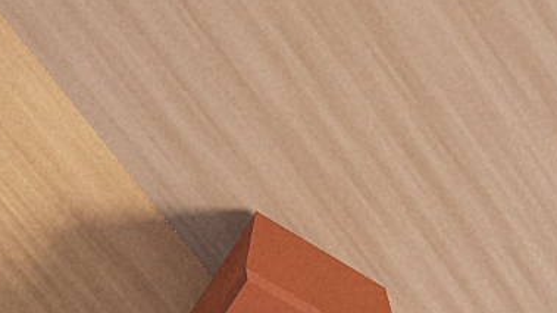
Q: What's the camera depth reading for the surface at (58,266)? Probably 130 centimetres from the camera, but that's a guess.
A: Around 15.8 centimetres
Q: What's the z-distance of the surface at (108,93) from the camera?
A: Around 14.9 centimetres
